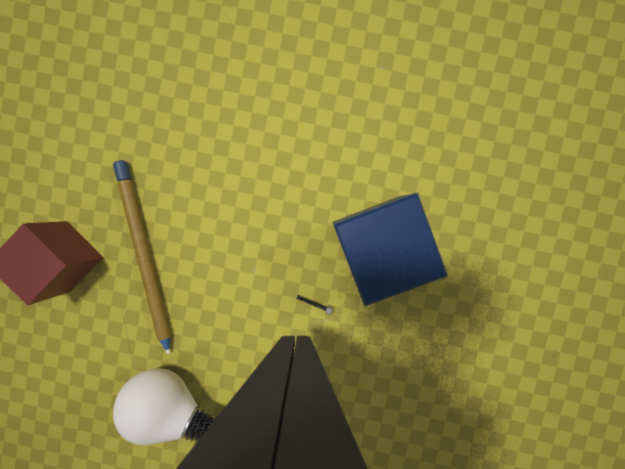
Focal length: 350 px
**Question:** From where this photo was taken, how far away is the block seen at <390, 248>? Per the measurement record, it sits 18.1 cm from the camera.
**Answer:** 18.1 cm

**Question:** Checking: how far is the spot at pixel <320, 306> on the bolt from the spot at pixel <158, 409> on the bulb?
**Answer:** 11.2 cm

